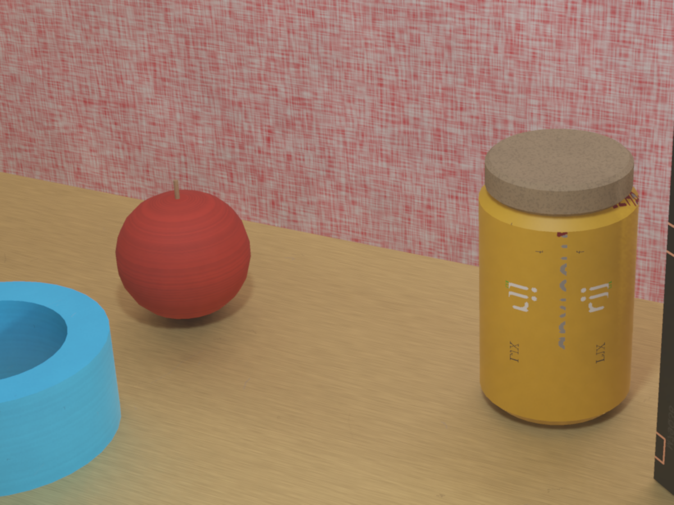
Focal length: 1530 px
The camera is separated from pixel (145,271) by 78.3 centimeters.
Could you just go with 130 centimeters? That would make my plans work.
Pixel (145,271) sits 78.3 centimeters from the camera.
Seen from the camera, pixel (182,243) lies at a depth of 77.8 centimeters.
